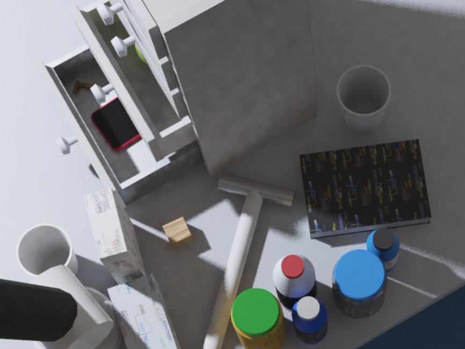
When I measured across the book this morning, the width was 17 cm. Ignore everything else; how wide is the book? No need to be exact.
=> 17 cm.
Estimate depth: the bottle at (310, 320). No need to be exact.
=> 170 cm.
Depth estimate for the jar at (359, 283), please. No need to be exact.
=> 172 cm.
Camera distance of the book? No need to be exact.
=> 185 cm.
